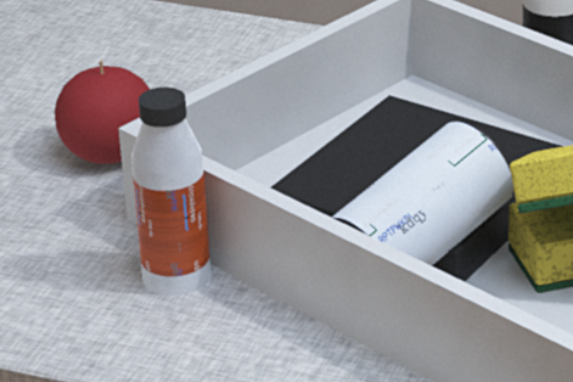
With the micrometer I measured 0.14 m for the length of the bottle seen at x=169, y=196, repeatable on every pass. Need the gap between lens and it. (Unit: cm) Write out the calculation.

Real size ≈ 14.0 cm (given)
Edge pixels: (161, 88), (178, 294)
Size in pixels = √((178 − 161)² + (294 − 88)²) = 207 px
Focal length ≈ 2020 px
Distance from the camera = focal length × real size ÷ size in pixels = 2020 × 14.0 ÷ 207 = 136.6 cm
